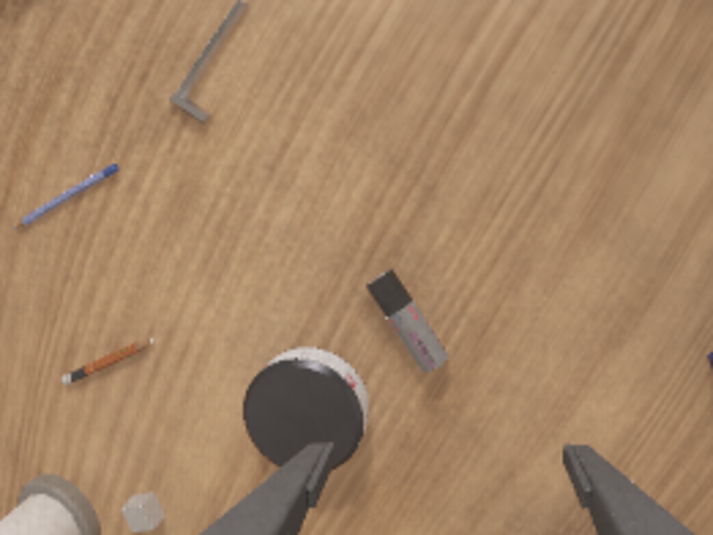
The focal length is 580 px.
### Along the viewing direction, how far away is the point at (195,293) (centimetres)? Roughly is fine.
41 centimetres

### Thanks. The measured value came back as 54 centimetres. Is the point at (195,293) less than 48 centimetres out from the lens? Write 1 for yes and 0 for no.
0

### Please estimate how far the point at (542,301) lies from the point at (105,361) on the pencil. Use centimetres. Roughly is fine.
44 centimetres

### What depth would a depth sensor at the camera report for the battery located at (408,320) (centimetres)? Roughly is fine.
48 centimetres

